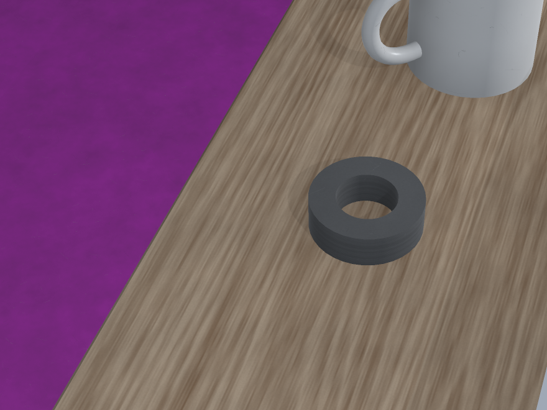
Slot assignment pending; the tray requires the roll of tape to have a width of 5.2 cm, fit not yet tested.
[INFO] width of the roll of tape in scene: 5.8 cm
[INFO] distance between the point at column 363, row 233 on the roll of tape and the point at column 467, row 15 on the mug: 14.5 cm
